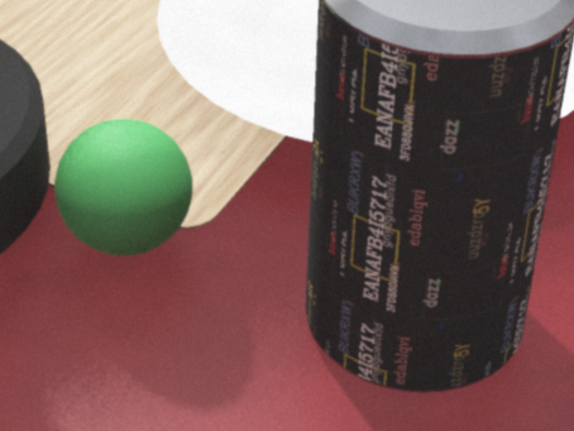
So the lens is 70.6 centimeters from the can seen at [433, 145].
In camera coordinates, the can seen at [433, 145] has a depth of 70.6 centimeters.
